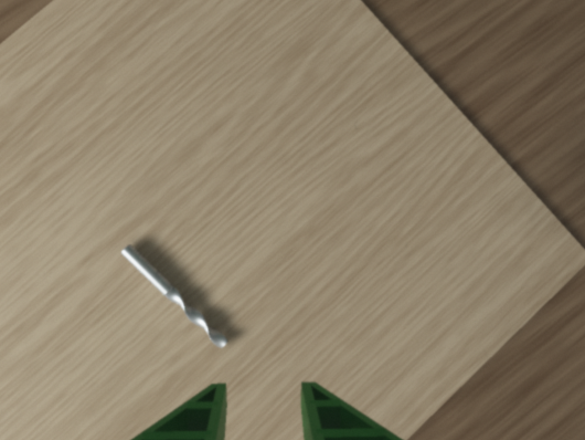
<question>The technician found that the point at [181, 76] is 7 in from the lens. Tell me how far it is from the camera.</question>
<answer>7 in</answer>
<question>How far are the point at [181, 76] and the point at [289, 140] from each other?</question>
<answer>1.9 in</answer>
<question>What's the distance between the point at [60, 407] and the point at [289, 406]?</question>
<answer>3.4 in</answer>
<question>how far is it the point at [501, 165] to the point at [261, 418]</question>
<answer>5.4 in</answer>
